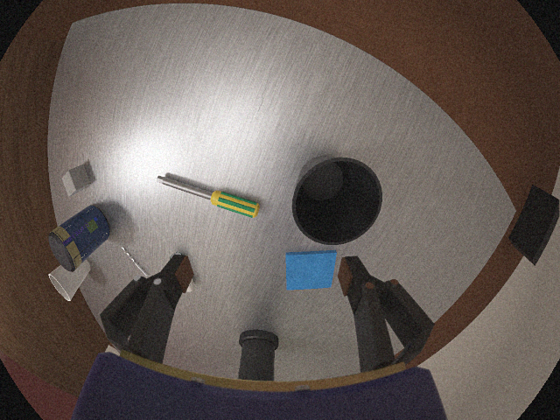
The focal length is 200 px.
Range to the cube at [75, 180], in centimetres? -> 19.4 cm
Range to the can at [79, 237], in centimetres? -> 18.8 cm
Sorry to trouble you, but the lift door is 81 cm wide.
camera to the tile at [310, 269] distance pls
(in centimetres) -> 28.1 cm
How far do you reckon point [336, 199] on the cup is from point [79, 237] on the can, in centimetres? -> 38.1 cm
